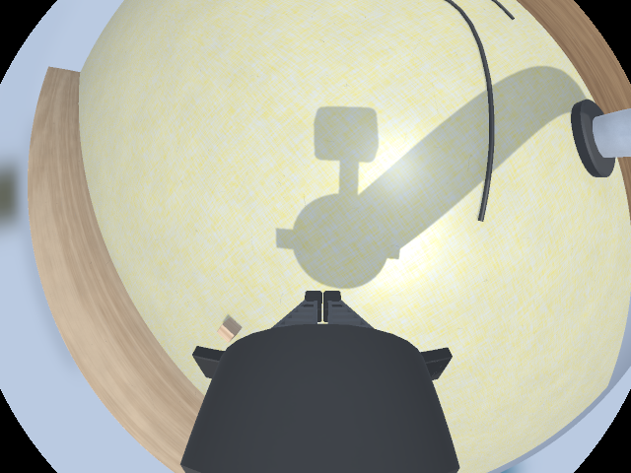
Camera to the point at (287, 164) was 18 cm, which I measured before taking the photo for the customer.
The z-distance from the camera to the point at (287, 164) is 18 cm.
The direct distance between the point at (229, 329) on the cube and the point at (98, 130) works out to 51 cm.
